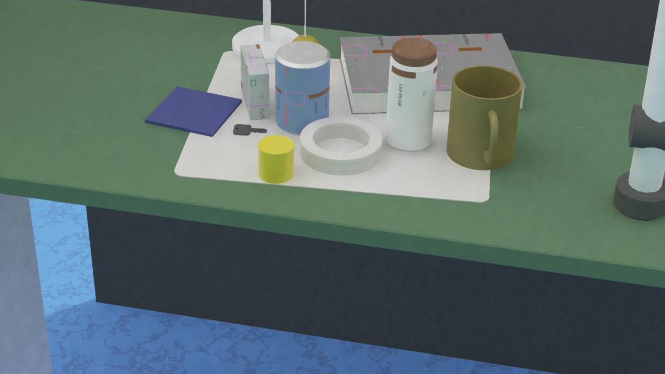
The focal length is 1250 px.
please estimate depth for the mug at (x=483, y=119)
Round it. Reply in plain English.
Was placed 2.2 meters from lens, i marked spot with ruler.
The distance from the camera to the mug at (x=483, y=119) is 2.2 meters.
